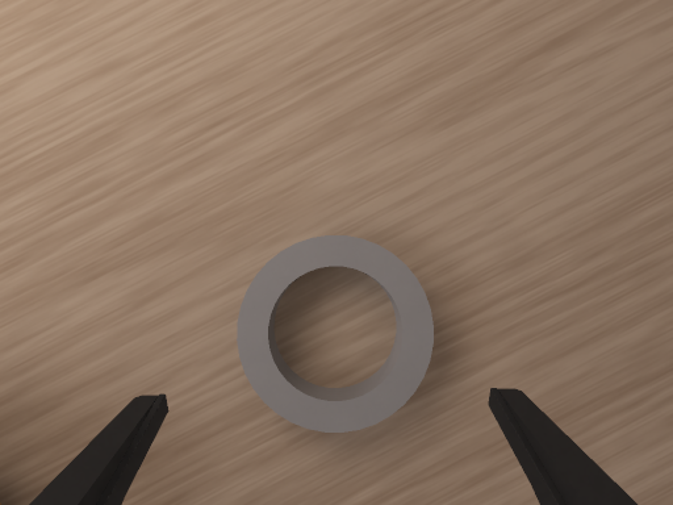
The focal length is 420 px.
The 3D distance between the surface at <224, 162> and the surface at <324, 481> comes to 20.8 centimetres.
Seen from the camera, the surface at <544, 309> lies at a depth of 26 centimetres.
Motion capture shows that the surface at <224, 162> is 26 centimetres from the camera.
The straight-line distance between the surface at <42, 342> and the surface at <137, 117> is 15.1 centimetres.
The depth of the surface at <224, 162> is 26 centimetres.
